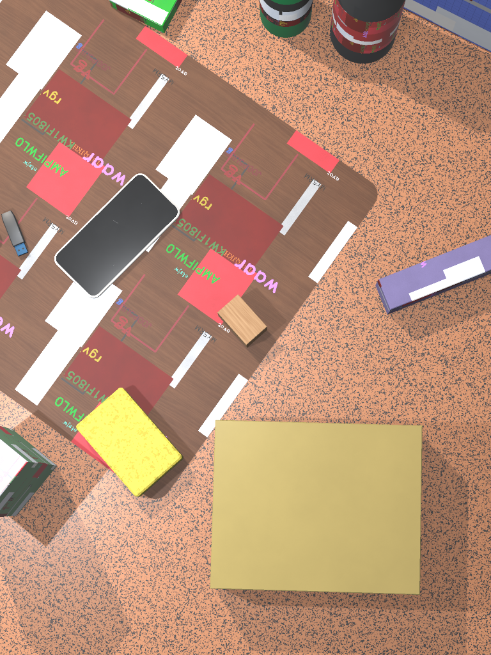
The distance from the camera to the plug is 5.5 ft.
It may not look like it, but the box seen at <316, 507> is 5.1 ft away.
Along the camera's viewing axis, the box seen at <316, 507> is 5.1 ft out.
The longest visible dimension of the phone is 0.5 ft.
